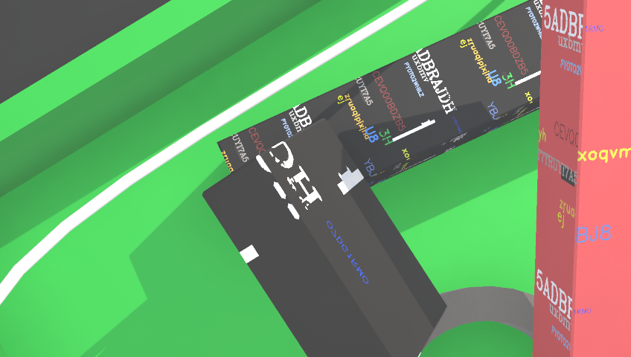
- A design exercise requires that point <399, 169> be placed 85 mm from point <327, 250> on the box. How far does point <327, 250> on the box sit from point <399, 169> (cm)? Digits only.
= 10.6
